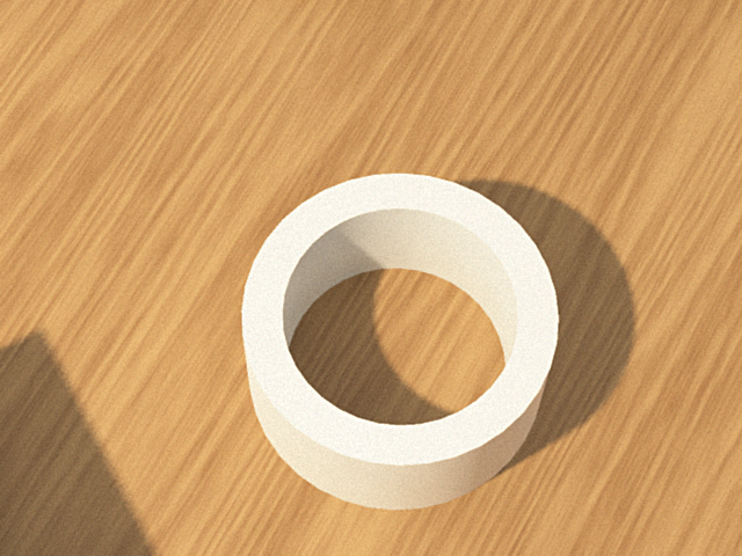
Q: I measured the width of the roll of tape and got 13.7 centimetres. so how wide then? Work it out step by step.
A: Physical size = 13.7 cm (given)
No estimate is needed, so the answer is 13.7 cm.
